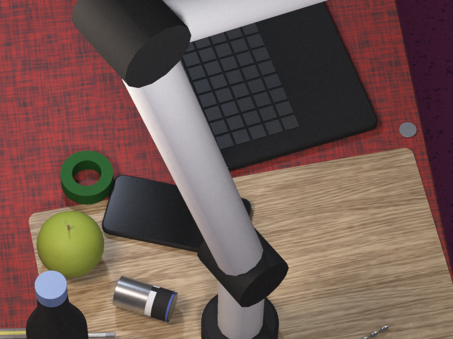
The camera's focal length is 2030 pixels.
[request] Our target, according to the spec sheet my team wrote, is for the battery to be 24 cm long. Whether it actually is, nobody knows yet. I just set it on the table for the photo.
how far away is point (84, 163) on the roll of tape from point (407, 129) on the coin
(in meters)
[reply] 0.36 metres.
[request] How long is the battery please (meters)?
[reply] 0.07 metres.
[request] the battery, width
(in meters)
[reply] 0.03 metres.
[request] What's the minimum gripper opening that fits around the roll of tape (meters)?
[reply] 0.06 metres.
